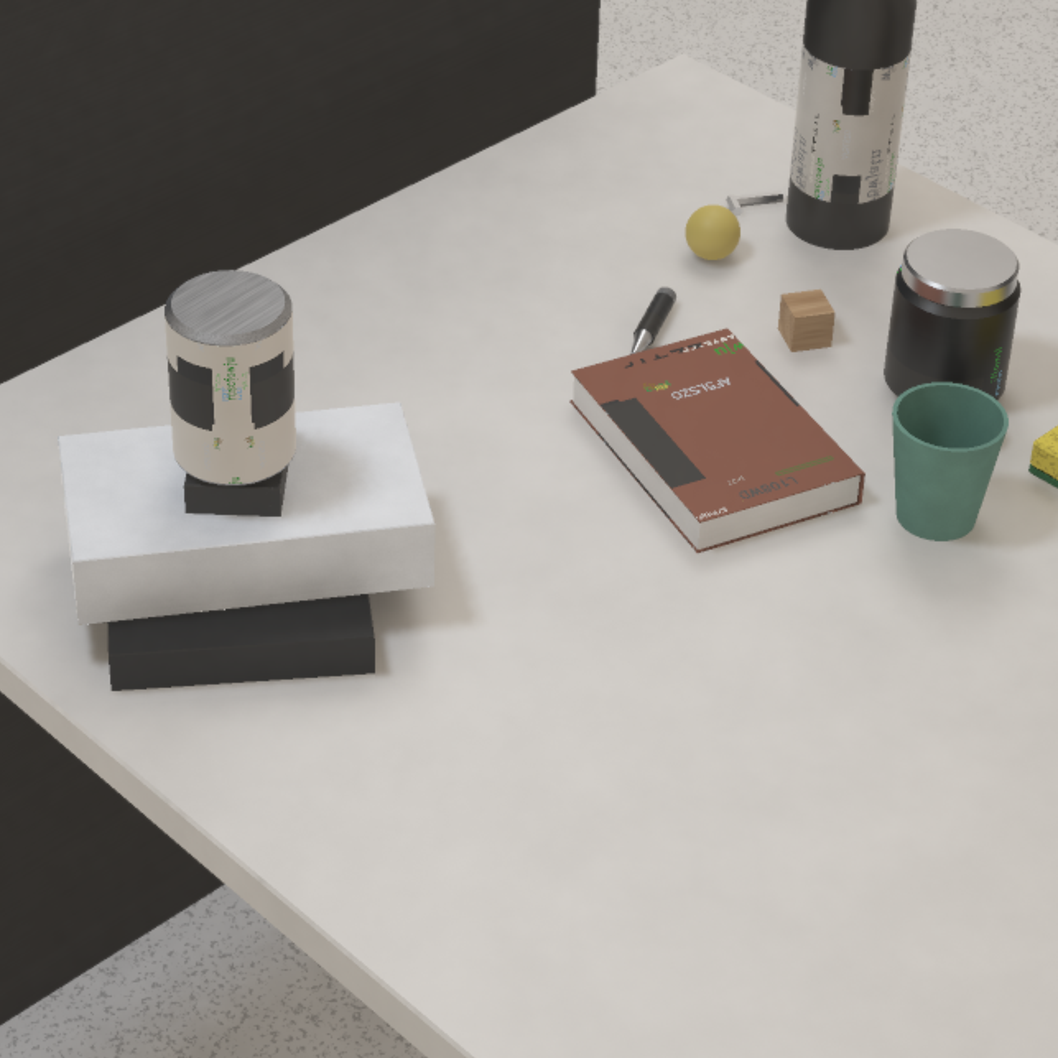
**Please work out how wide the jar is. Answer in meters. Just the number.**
0.08

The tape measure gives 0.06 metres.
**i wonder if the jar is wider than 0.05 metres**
yes

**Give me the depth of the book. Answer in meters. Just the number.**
1.42

